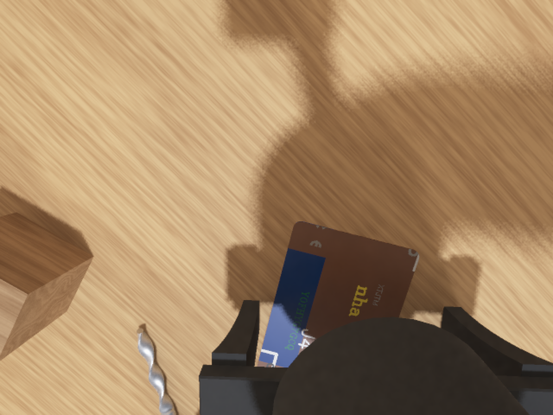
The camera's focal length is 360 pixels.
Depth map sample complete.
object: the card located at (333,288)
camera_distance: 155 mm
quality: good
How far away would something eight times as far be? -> 1240 mm
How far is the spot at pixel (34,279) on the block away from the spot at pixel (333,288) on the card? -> around 115 mm
